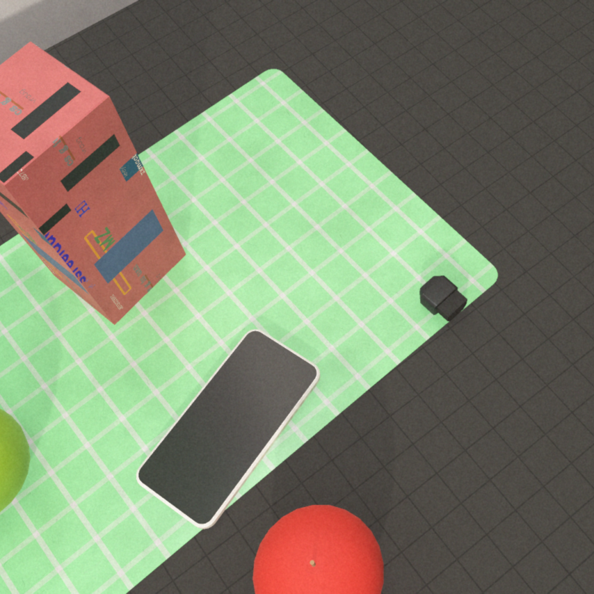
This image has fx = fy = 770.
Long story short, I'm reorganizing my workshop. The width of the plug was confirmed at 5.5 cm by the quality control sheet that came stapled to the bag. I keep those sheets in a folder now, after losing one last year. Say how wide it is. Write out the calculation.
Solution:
Physical size = 5.5 cm (from the question)
There's nothing to calculate: the width is 5.5 cm.
